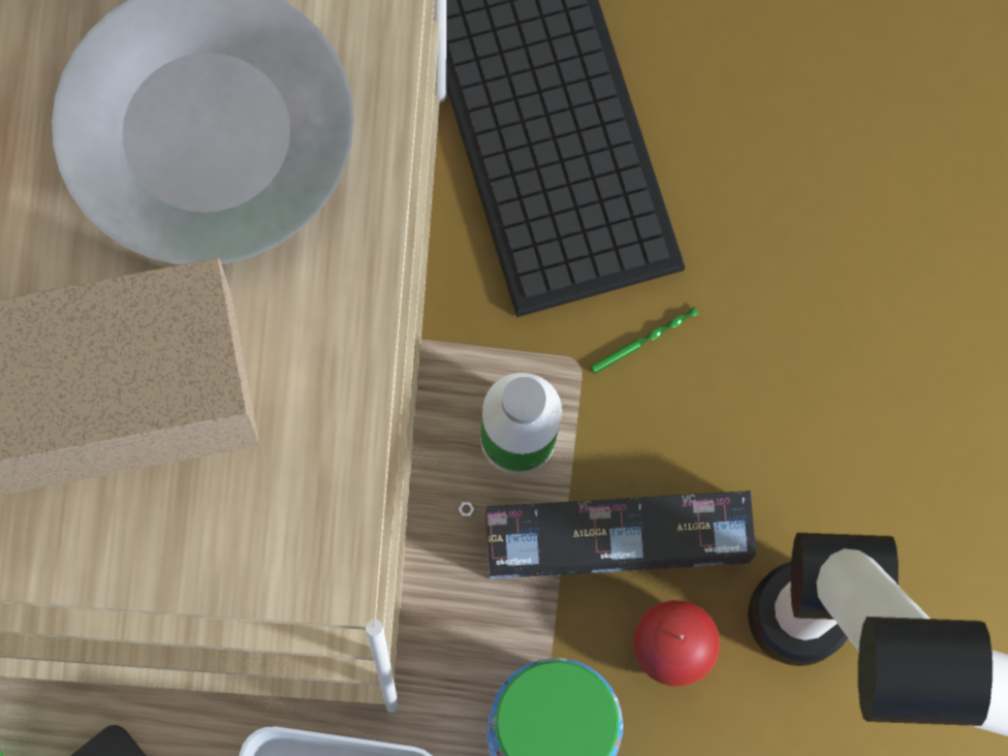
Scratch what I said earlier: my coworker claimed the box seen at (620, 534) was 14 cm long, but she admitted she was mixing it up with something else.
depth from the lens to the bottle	157 cm
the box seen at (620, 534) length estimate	19 cm
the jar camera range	152 cm
